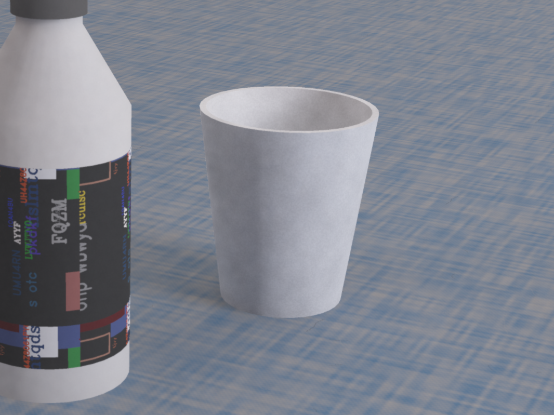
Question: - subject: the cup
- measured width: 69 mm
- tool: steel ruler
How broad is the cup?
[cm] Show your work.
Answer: Real span ~ 6.9 cm, as given
There's nothing to calculate: the width is 6.9 cm.
